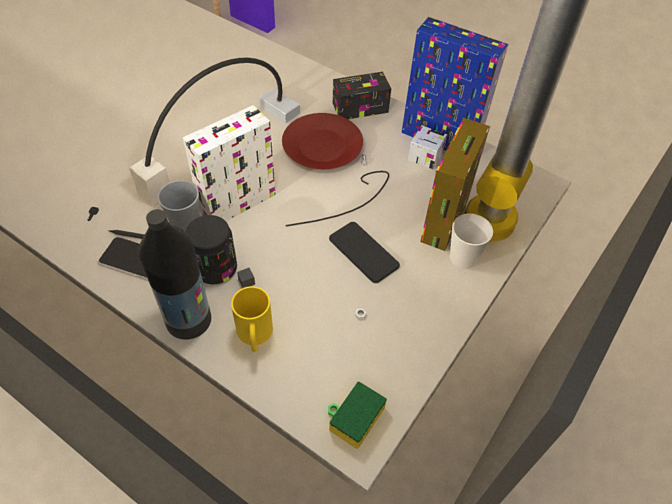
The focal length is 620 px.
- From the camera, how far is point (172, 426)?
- about 1.801 meters
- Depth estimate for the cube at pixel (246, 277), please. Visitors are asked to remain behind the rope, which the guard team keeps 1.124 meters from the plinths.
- about 1.237 meters
